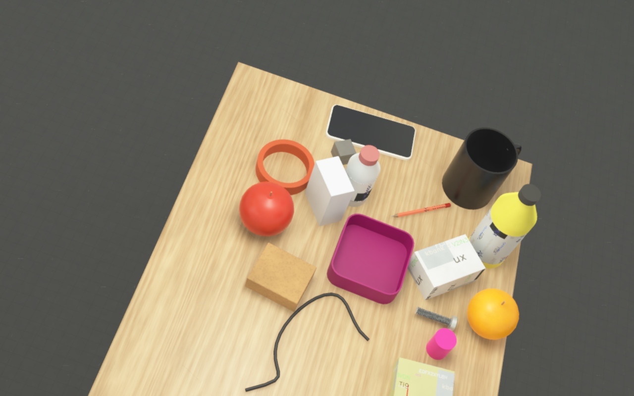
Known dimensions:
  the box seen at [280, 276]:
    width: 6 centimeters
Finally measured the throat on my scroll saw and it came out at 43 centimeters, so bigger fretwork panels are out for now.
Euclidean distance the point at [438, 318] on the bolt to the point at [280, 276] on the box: 18 centimeters
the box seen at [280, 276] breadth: 6 centimeters
